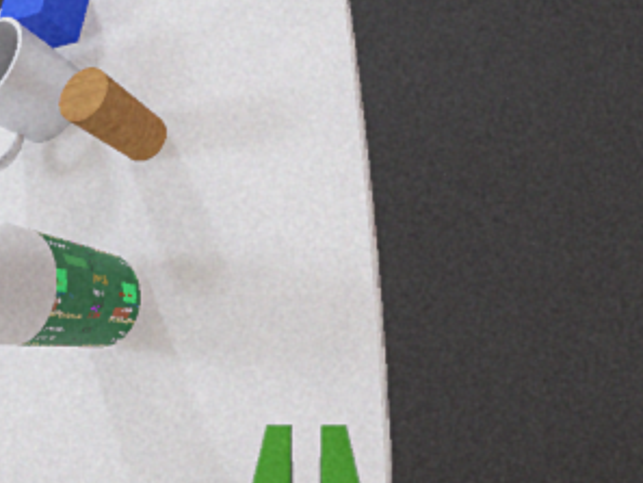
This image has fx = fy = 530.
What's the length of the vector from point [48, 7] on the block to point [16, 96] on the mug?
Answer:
0.088 m
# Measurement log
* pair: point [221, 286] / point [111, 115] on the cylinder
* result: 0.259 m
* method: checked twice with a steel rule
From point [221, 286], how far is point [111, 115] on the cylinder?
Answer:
0.259 m
